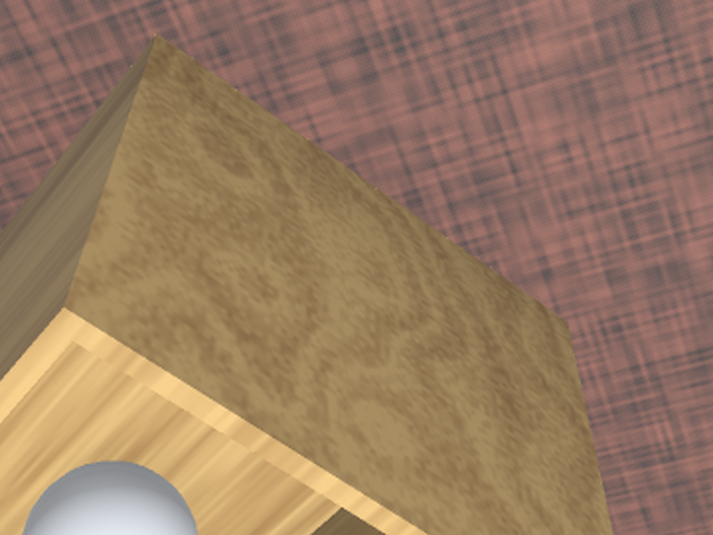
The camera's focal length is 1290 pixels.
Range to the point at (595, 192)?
260 mm.
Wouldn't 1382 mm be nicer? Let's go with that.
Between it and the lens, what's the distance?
260 mm.
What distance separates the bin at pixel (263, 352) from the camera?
193 mm.
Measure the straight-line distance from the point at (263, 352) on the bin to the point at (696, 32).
106 mm.
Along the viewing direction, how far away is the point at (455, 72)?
246 mm.
